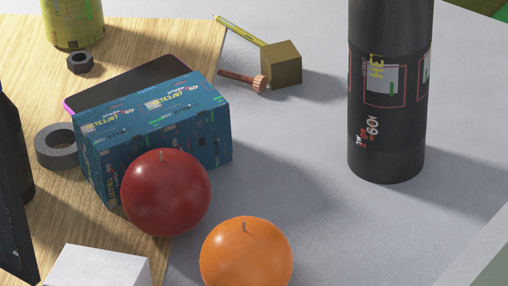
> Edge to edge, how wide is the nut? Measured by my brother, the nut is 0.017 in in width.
I think there's been a mix-up: it looks like 1.1 in, not 0.017 in.
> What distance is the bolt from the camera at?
Approximately 48.5 in
